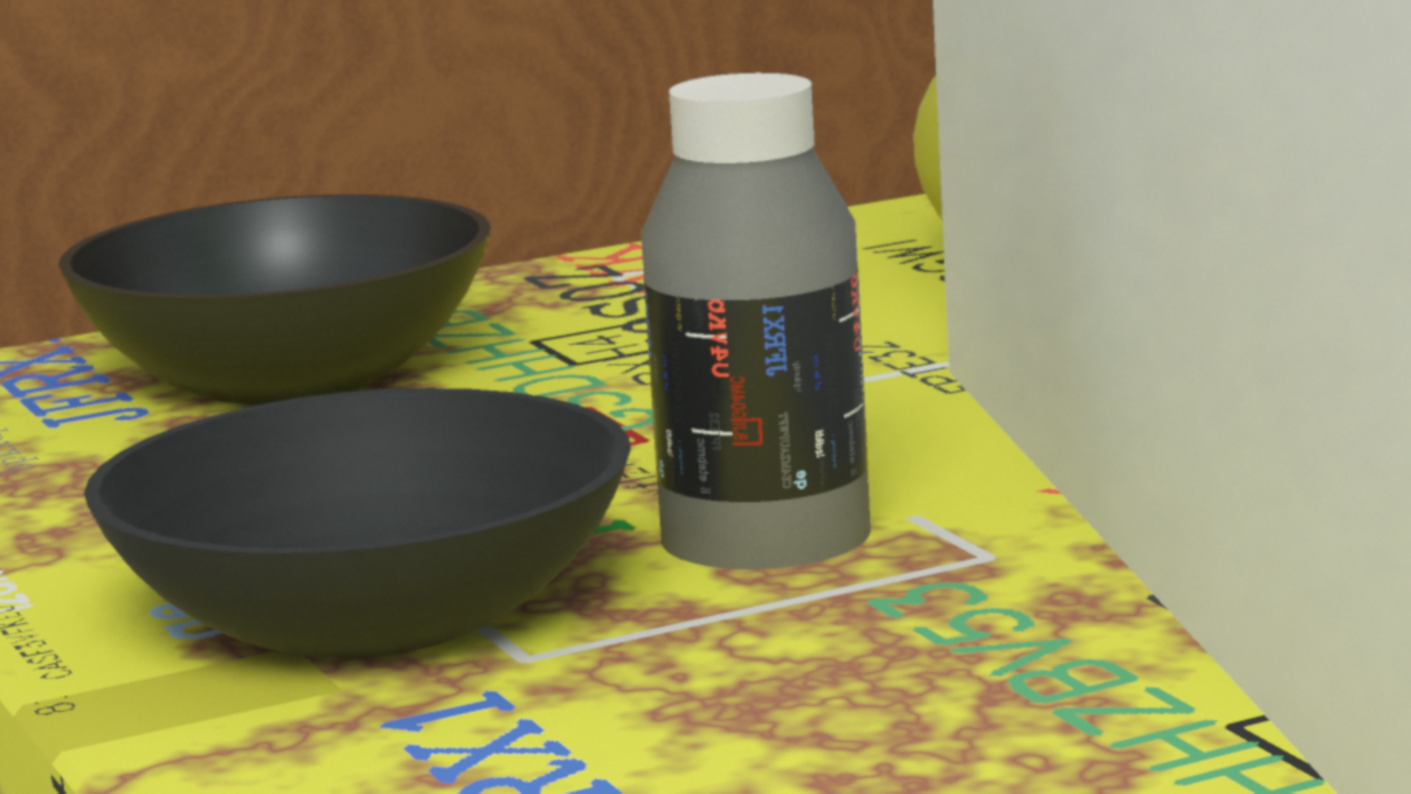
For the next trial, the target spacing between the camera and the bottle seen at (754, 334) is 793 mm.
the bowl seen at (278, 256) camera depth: 932 mm
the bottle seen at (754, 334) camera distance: 708 mm
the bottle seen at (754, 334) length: 105 mm
